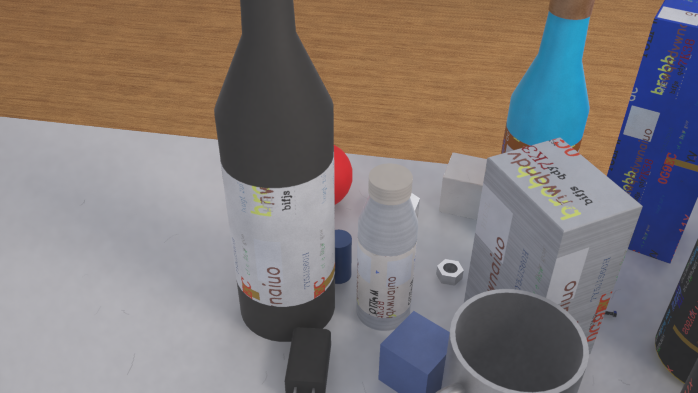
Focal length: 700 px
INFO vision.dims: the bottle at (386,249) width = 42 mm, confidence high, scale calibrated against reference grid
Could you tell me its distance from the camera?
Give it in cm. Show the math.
Actual span = 4.2 cm (given)
Endpoints: (357, 246), (416, 248)
Span in pixels = sqrt((416 - 357)**2 + (248 - 246)**2) = 59 px
Depth = focal length * actual span / span in pixels = 700 * 4.2 / 59 = 49.8 cm
